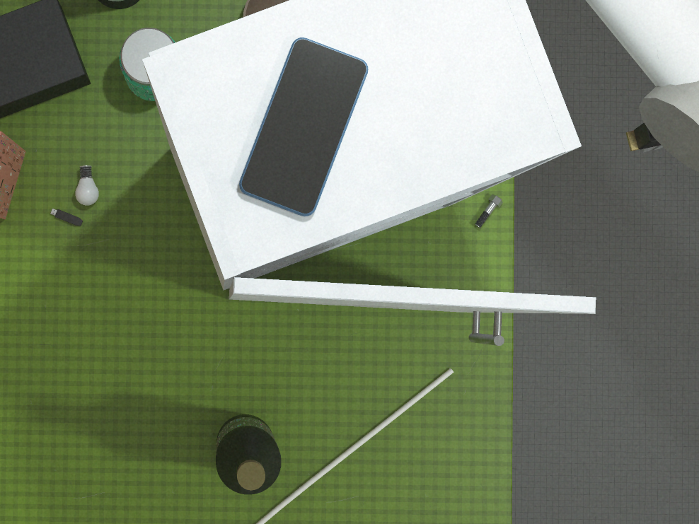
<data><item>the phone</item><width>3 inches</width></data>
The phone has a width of 3 inches.
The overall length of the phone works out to 6 inches.
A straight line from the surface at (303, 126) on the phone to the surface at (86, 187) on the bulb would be 25 inches long.
